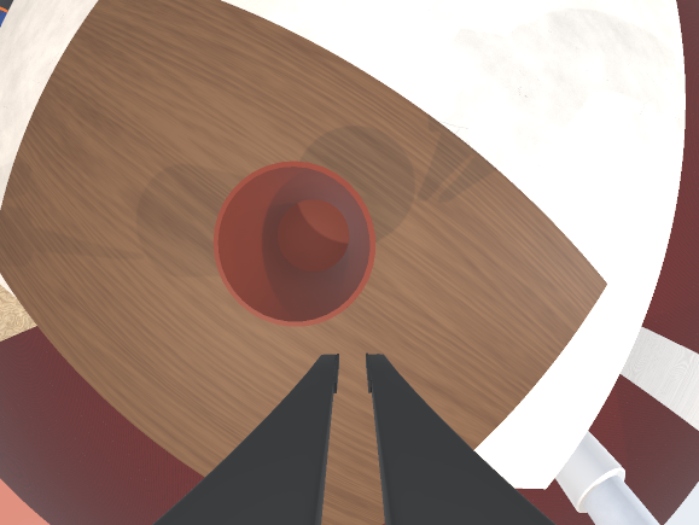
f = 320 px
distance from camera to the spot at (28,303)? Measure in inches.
11
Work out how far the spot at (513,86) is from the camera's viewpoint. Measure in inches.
9.2
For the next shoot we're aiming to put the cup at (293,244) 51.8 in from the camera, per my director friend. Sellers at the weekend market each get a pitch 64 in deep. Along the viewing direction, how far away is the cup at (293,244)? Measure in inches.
10
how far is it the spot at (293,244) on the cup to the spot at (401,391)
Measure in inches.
7.3
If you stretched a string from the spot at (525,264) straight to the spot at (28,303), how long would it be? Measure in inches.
23
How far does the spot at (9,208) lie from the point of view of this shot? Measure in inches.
10.3
